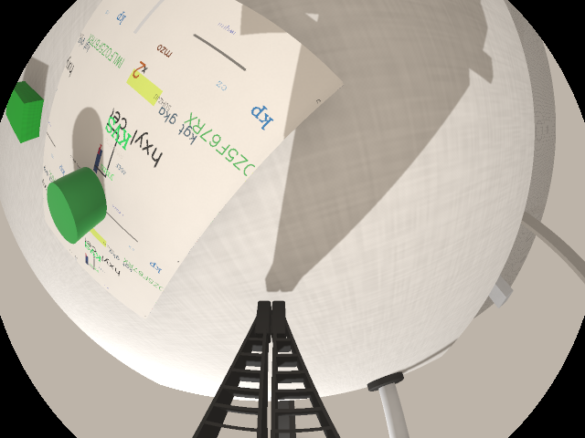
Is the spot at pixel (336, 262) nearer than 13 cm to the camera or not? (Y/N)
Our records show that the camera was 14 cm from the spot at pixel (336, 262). N
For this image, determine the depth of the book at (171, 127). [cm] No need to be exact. That's 7 cm.
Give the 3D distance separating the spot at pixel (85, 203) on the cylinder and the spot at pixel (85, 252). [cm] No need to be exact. I get 10 cm.
